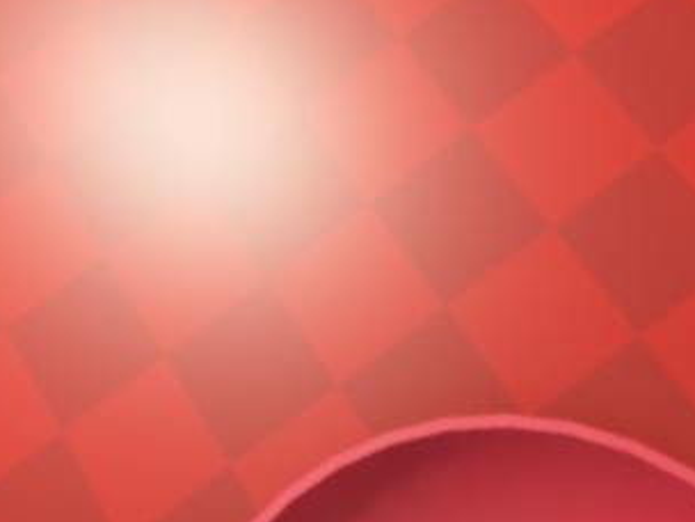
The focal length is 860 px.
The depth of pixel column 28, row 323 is 30 centimeters.
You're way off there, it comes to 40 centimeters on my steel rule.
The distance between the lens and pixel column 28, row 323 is 40 centimeters.
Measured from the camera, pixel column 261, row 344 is 38 centimeters away.
